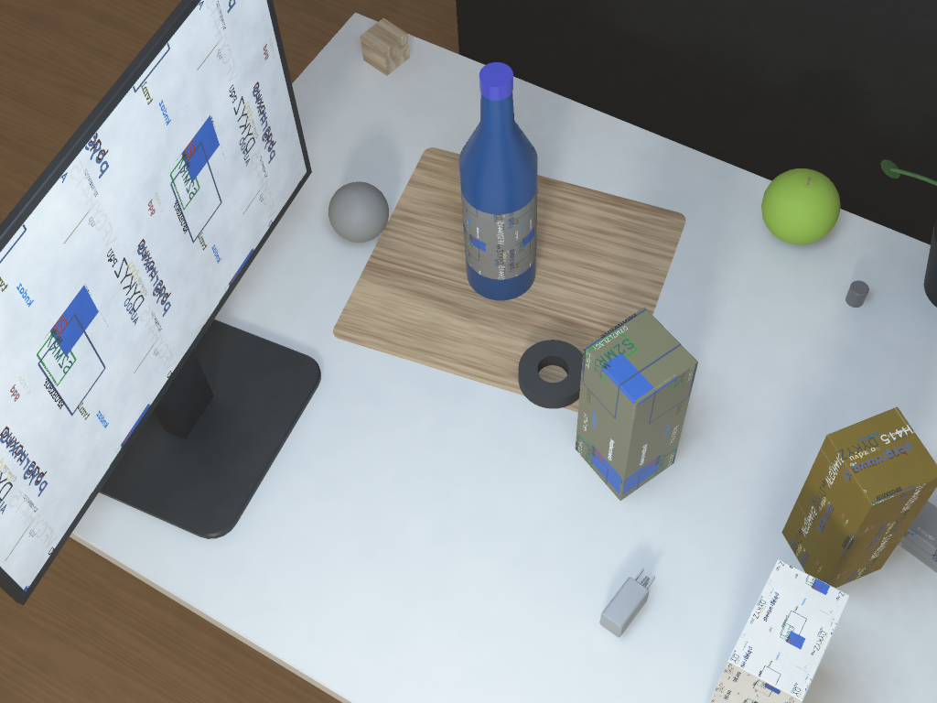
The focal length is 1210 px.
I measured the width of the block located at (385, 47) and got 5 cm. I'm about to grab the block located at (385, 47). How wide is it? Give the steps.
Physical span = 5.0 cm (as stated)
So the width is 5.0 cm.
